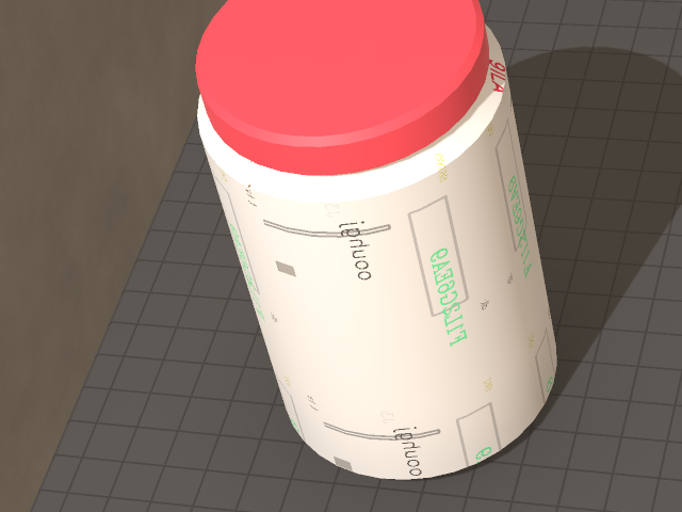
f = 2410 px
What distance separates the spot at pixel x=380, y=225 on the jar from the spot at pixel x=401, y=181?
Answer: 15 mm
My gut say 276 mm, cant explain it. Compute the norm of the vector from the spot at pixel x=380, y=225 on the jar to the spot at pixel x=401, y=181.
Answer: 15 mm
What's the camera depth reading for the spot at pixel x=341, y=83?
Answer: 663 mm
